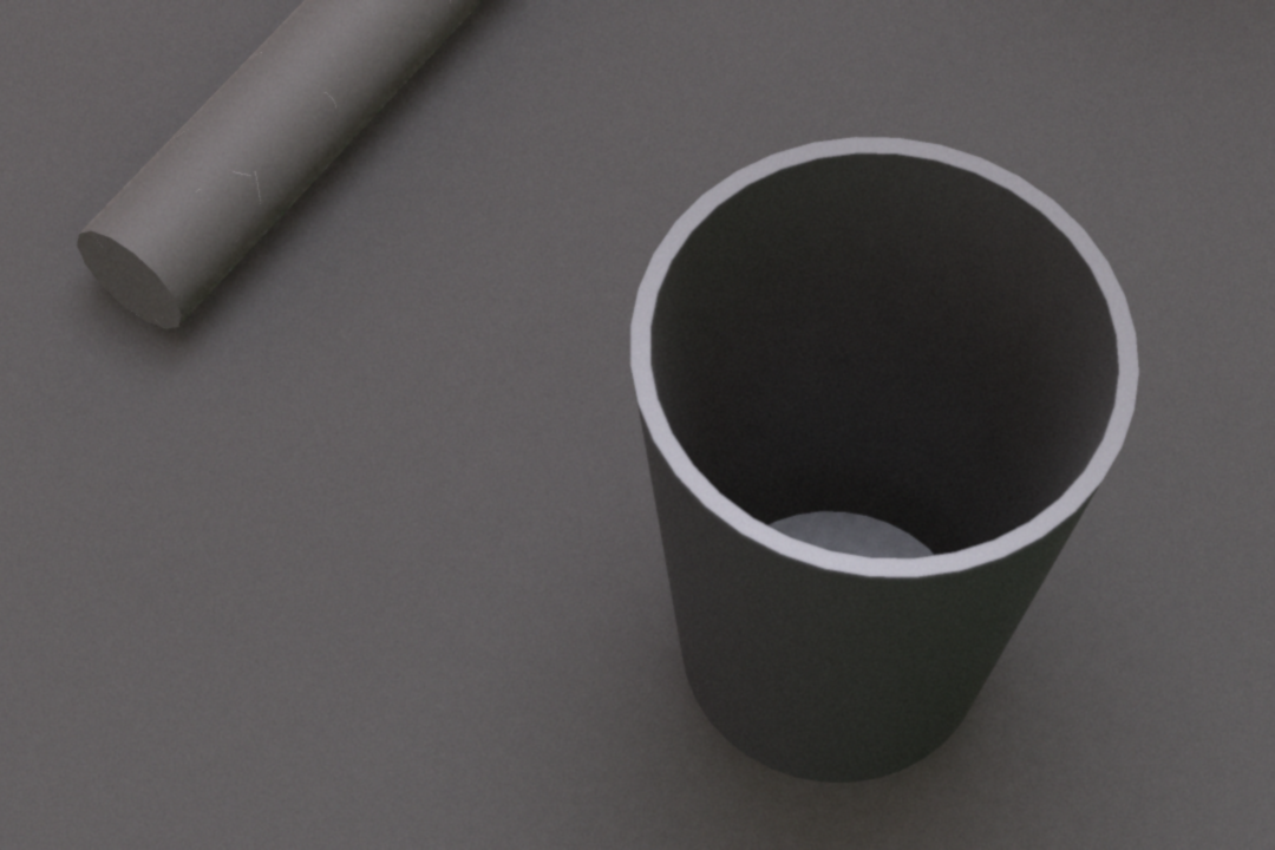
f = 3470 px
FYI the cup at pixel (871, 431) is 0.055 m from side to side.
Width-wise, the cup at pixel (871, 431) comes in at 0.055 m.
